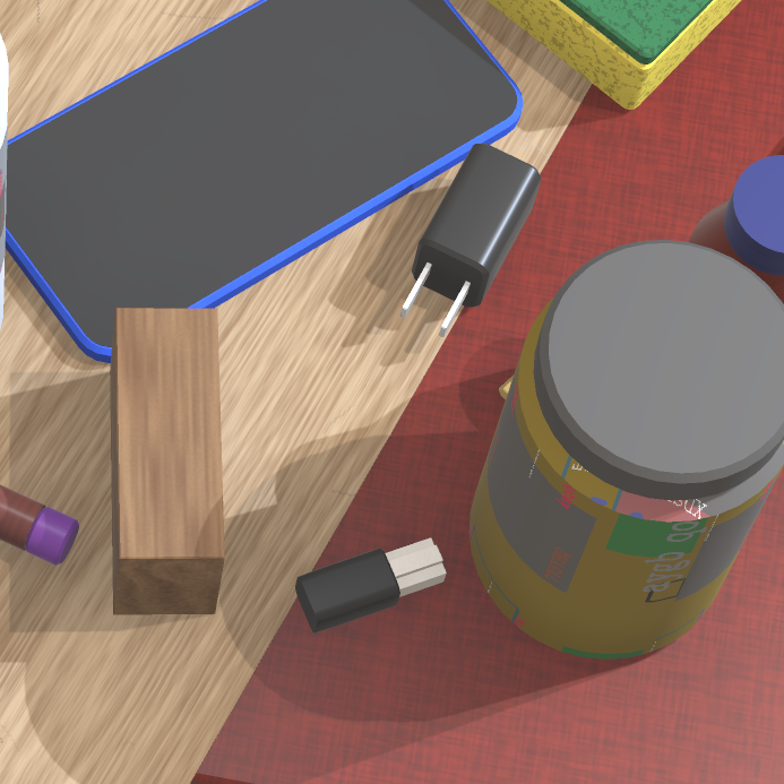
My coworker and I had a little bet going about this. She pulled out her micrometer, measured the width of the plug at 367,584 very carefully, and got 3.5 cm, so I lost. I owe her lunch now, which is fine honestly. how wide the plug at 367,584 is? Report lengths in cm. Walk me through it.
True size ≈ 3.5 cm (from the question)
So the width is 3.5 cm.
